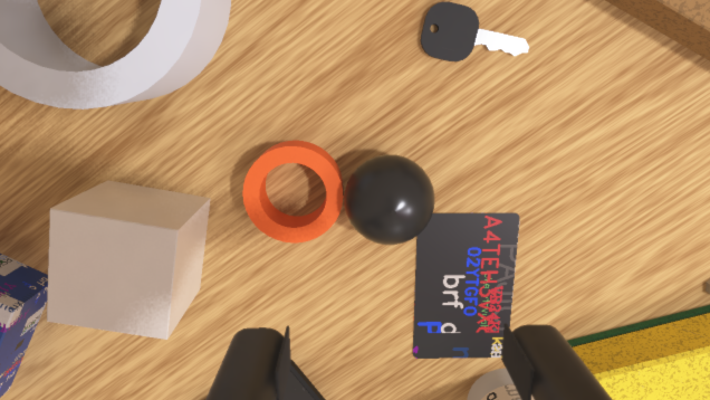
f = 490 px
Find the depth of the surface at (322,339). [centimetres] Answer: 27.6 centimetres
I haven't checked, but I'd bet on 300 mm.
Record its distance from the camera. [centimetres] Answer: 27.6 centimetres
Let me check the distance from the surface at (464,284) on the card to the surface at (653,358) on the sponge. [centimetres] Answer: 9.8 centimetres
